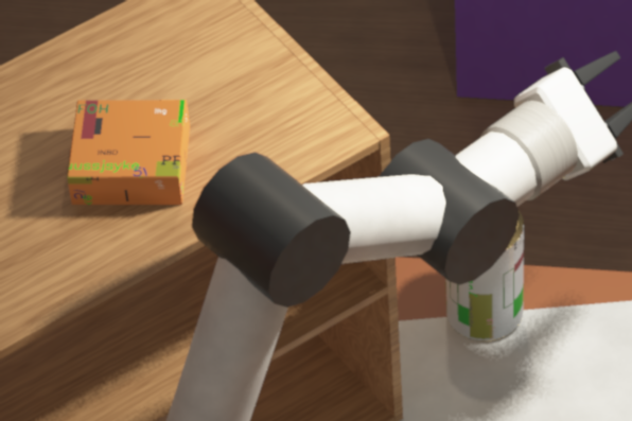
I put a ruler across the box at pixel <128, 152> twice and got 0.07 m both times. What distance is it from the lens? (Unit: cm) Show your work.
True size = 7.0 cm, as given
Opposite edges: (70, 152), (187, 152)
Apparent size = 187 - 70 = 117 px
Focal length ≈ 2860 px
Depth = focal length * true size / apparent size = 2860 * 7.0 / 117 = 171.1 cm
